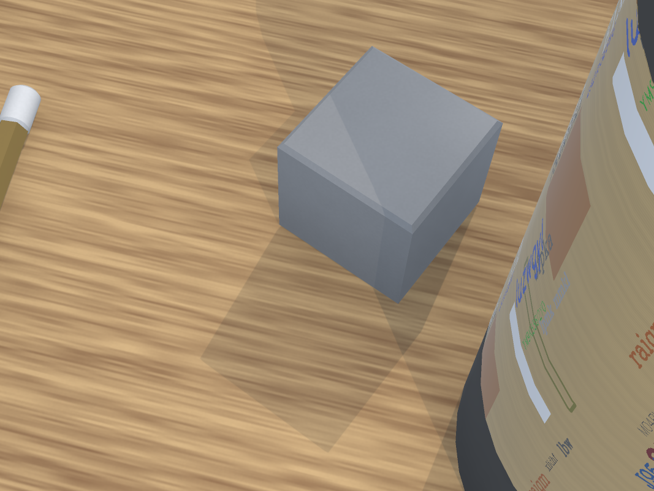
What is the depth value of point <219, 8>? 322 mm
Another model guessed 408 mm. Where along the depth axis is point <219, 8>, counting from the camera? 322 mm
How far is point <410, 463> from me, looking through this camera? 253 mm
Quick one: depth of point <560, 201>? 155 mm
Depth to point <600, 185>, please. 135 mm
